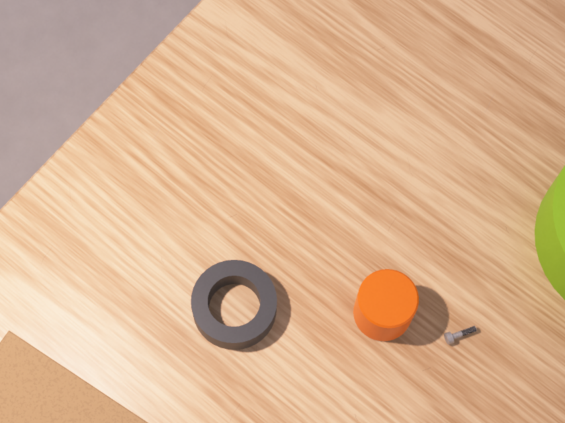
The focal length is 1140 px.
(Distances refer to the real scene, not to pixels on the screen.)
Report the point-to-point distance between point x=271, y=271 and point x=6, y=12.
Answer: 112.5 cm
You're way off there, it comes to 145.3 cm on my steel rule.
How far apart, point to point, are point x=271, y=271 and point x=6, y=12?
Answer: 145.3 cm
